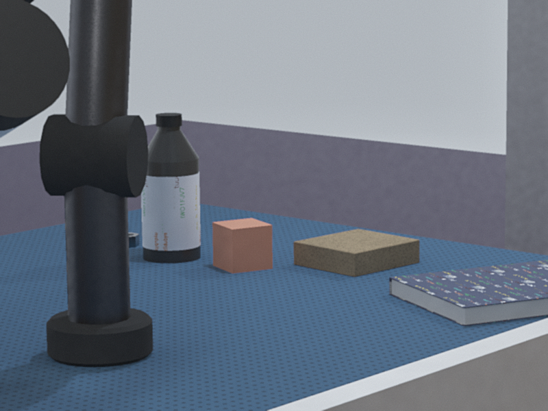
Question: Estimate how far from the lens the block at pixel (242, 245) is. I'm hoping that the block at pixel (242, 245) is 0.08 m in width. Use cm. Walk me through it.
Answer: Real size ≈ 6.7 cm
Endpoints: (213, 246), (272, 244)
Size in pixels = √((272 - 213)² + (246 - 244)²) = 59 px
Focal length ≈ 1800 px
Distance = focal length · real size / size in pixels = 1800 · 6.7 / 59 = 204.4 cm
